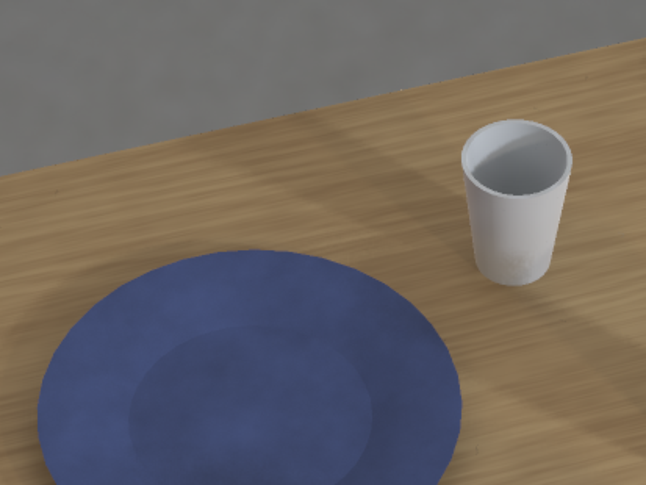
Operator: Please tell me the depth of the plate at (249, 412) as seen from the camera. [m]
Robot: 2 metres
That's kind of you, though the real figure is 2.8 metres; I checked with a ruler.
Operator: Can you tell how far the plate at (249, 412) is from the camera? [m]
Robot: 2.8 metres
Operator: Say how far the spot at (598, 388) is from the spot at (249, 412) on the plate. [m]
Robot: 0.3 metres
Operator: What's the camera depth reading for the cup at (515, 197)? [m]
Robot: 2.8 metres
